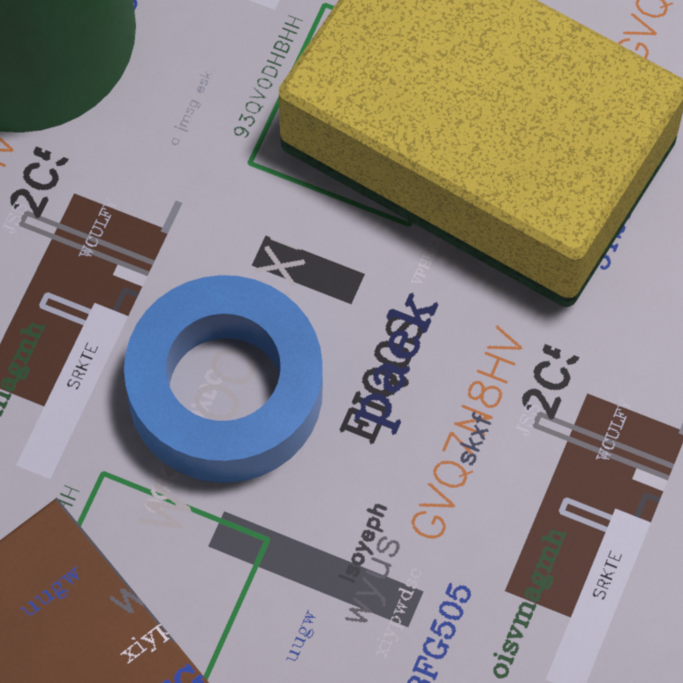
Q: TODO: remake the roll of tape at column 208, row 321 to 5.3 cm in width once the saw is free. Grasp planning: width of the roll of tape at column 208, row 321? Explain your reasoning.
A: Depth ≈ 87.9 cm
Edge pixels: (125, 378), (322, 378)
Size in pixels = 322 − 125 = 197 px
Focal length ≈ 3150 px
Real size = depth × size in pixels ÷ focal length = 87.9 × 197 ÷ 3150 = 5.5 cm
